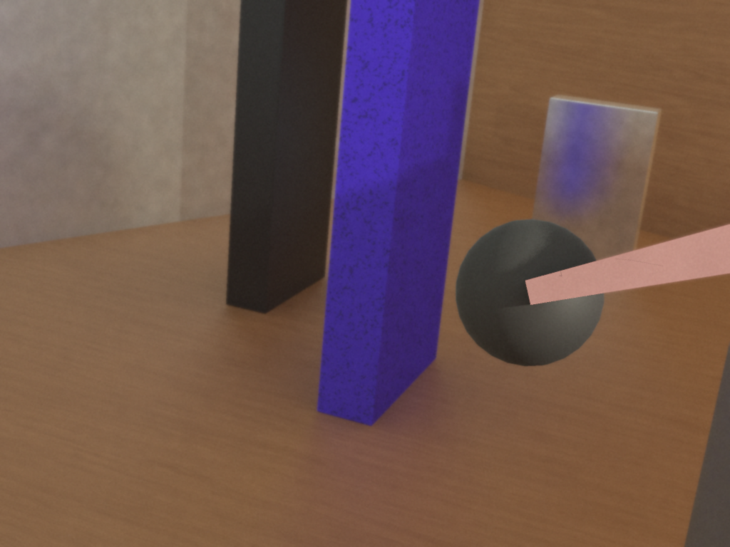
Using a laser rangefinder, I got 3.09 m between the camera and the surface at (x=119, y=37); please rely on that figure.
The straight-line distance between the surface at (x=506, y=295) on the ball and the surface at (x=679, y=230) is 3.76 m.
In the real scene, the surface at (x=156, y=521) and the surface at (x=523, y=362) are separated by 1.52 m, point to point.
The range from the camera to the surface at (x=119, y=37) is 3.09 m.
